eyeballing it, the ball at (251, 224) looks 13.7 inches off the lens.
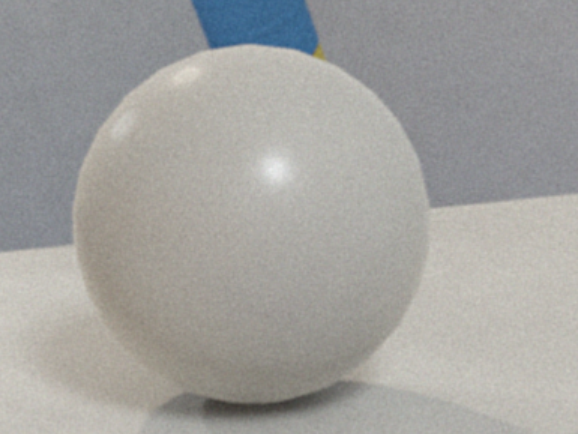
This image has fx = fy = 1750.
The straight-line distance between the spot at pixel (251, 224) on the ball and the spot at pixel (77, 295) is 5.2 inches.
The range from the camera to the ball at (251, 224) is 11.7 inches.
